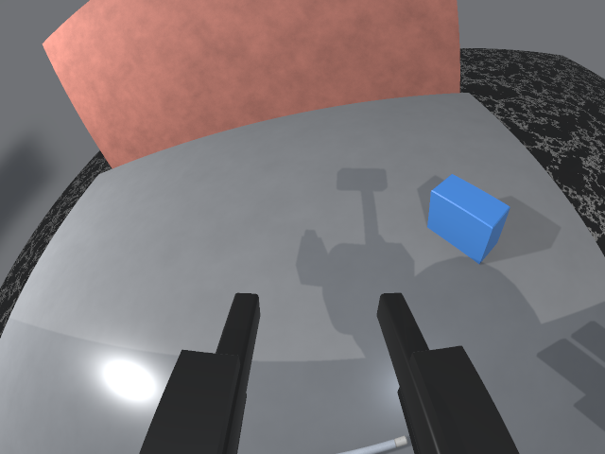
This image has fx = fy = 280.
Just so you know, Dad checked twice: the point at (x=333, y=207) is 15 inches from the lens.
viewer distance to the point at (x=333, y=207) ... 15 inches
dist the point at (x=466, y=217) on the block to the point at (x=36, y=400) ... 26 inches
